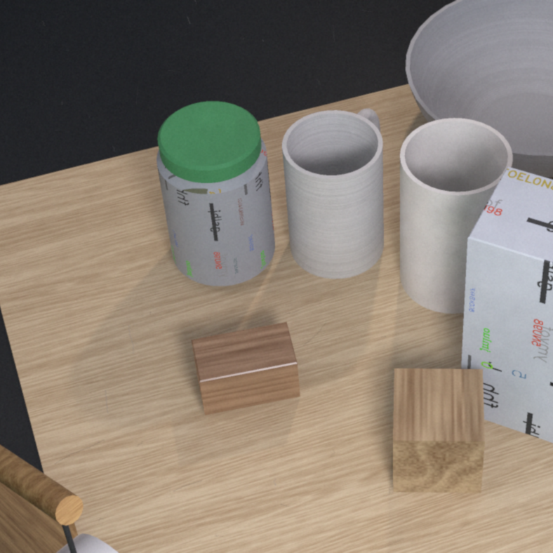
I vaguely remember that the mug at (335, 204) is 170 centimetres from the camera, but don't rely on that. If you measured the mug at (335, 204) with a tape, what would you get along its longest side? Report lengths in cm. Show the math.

Distance ≈ 98.9 cm
Opposite edges: (331, 110), (337, 278)
Size in the image = sqrt((337 - 331)^2 + (278 - 110)^2) = 168 px
Focal length ≈ 1450 px
Physical size = distance * size in the image / focal length = 98.9 * 168 / 1450 = 11.5 cm
